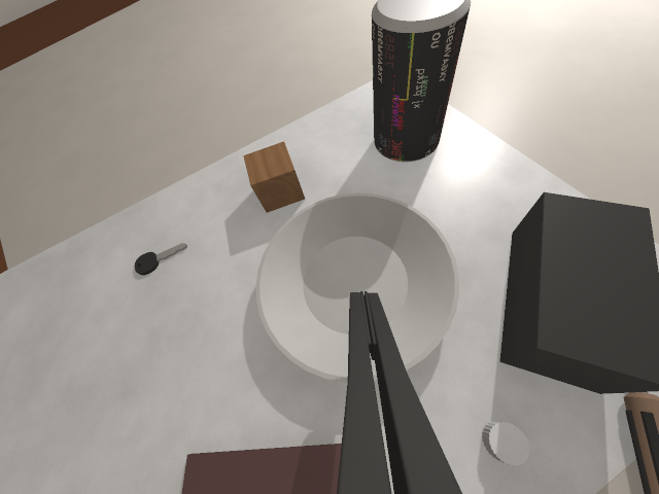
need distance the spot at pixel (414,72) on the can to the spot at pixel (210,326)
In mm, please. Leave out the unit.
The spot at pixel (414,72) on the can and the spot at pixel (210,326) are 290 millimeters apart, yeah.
290
